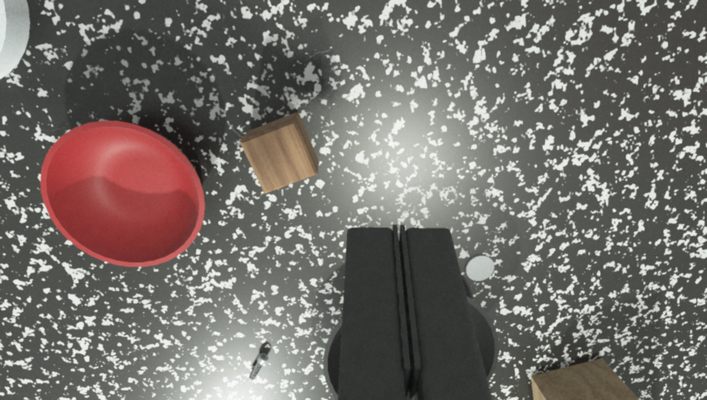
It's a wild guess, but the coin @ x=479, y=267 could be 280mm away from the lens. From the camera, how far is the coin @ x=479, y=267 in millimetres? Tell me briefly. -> Seen from the camera, the coin @ x=479, y=267 lies at a depth of 285 millimeters.
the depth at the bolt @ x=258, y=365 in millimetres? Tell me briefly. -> Relative to the camera, the bolt @ x=258, y=365 sits at a depth of 298 millimeters.
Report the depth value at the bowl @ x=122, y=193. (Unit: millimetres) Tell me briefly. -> The depth of the bowl @ x=122, y=193 is 246 millimeters.
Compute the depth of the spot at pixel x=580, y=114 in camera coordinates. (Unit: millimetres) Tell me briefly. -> In camera coordinates, the spot at pixel x=580, y=114 has a depth of 252 millimeters.
